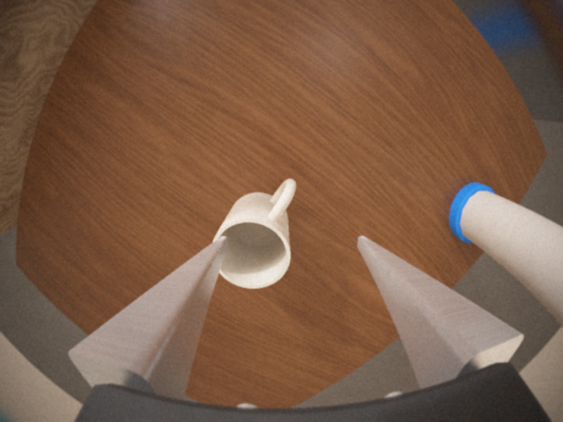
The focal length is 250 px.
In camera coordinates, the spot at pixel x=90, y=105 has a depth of 26 cm.
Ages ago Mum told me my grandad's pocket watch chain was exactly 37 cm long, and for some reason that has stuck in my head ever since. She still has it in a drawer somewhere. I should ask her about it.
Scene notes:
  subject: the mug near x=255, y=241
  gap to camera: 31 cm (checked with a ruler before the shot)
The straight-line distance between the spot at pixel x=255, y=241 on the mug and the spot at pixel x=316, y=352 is 24 cm.
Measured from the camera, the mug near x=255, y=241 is 31 cm away.
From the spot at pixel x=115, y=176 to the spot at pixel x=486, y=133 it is 52 cm.
